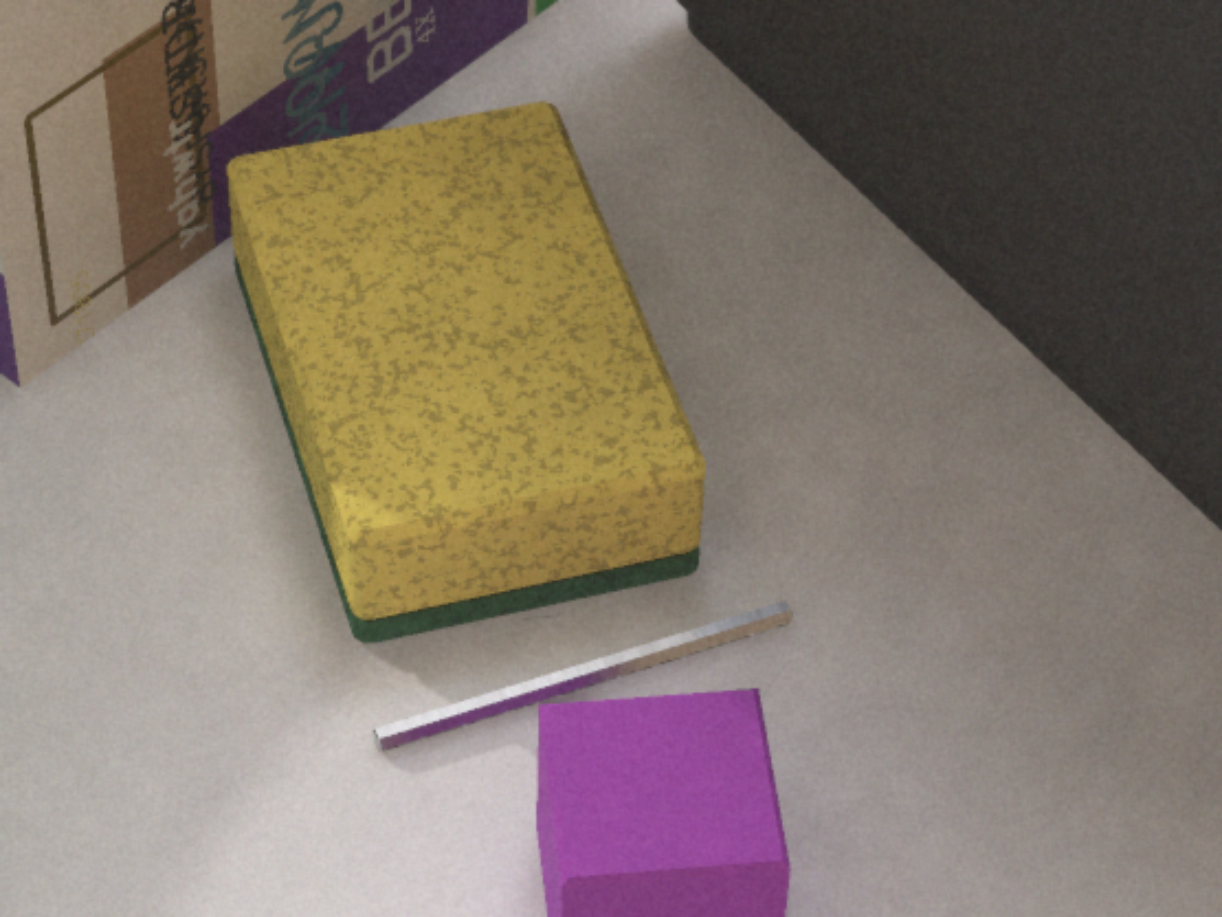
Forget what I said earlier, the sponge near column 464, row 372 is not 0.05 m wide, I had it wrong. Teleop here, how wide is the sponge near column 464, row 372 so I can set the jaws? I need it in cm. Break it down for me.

Depth: about 67.9 cm
Opposite edges: (284, 424), (639, 309)
Size in pixels = sqrt((639 - 284)^2 + (424 - 309)^2) = 373 px
Focal length: about 3620 px
Real size = depth * size in pixels / focal length = 67.9 * 373 / 3620 = 7.0 cm
